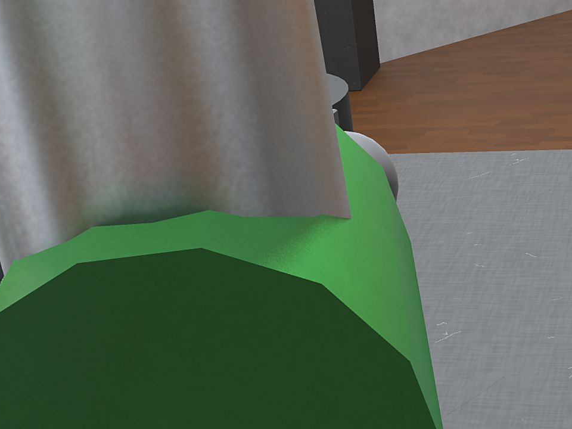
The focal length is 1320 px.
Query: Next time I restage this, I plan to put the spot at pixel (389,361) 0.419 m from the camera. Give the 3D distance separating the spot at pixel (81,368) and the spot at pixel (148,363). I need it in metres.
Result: Somewhere around 0.012 meters.
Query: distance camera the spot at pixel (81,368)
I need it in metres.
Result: Close to 0.242 meters.
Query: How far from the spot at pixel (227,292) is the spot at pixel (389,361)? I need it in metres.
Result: Just about 0.032 meters.
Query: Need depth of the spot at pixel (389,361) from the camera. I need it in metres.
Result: Its depth is about 0.24 meters.
